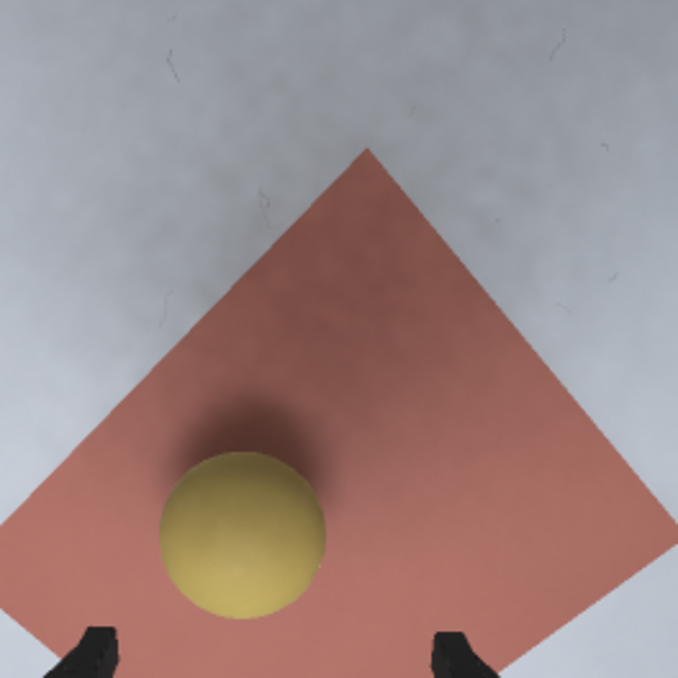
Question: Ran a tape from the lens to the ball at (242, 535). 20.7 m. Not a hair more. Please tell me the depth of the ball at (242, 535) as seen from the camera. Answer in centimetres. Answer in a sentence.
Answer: Roughly 20.7 cm. The 20.7 m figure must have the wrong number or unit.

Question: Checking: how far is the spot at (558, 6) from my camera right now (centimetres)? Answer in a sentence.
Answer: It's 27.2 cm away.

